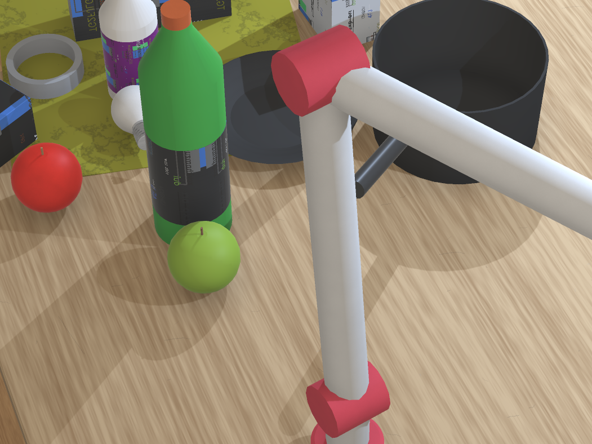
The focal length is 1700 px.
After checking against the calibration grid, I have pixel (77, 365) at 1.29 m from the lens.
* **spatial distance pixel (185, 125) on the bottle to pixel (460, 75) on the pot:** 0.33 m.
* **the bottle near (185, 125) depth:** 1.27 m.
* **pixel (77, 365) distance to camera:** 1.29 m.
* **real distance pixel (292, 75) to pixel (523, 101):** 0.44 m.
